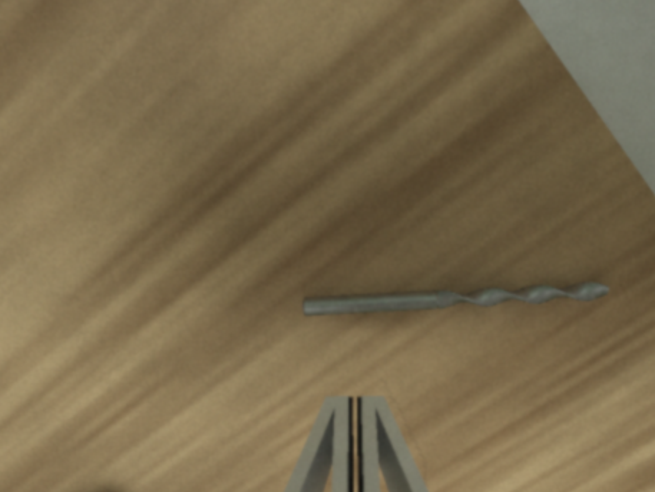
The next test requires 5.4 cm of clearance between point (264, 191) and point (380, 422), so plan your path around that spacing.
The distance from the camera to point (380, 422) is 9.7 cm.
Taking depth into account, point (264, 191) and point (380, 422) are 4.4 cm apart.
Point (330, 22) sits 10.2 cm from the camera.
